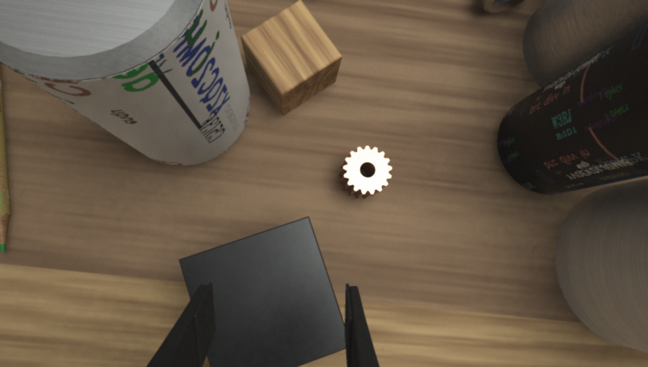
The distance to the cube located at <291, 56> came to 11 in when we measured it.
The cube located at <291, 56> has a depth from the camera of 11 in.
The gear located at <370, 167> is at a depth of 11.8 in.
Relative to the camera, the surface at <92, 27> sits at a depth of 5.8 in.
